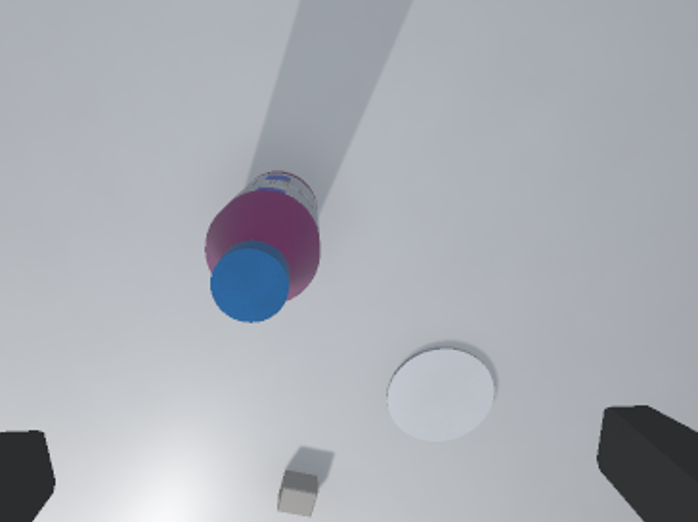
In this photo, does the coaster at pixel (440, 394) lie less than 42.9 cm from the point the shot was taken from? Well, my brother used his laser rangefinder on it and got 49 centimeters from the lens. no
